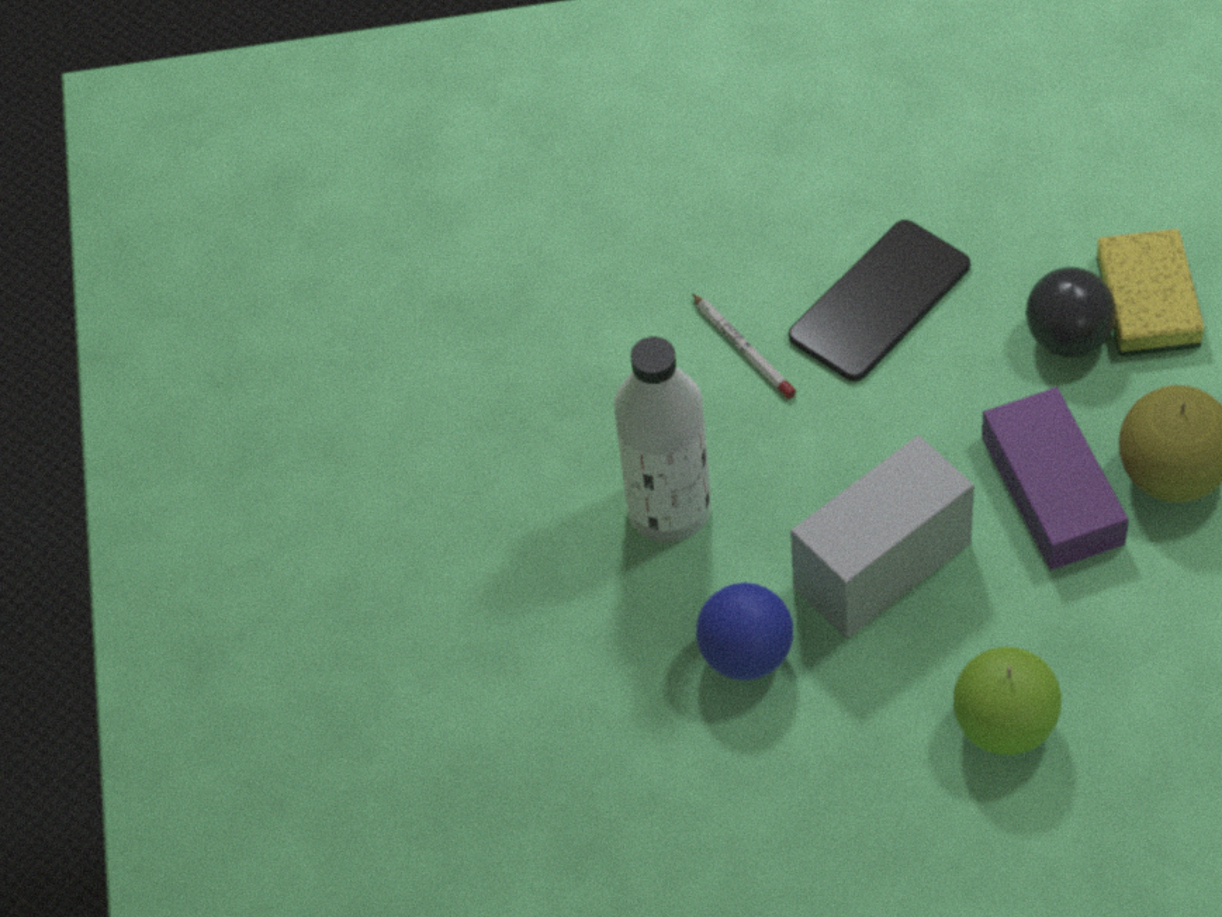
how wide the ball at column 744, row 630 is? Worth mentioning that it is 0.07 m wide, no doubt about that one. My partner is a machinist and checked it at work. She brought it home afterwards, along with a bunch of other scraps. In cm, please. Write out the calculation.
Actual size = 7.0 cm (from the question)
No estimate is needed, so the answer is 7.0 cm.
